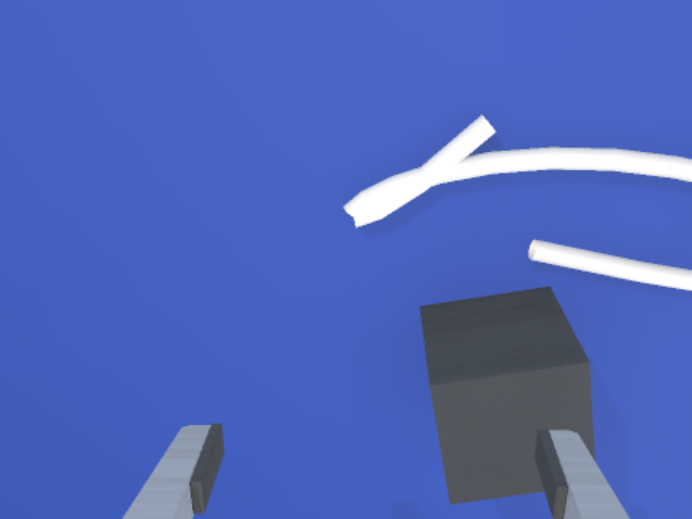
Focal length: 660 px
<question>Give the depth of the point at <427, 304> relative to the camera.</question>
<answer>222 mm</answer>
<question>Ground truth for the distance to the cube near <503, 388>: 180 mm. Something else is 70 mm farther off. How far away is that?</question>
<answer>250 mm</answer>
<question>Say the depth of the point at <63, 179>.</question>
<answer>206 mm</answer>
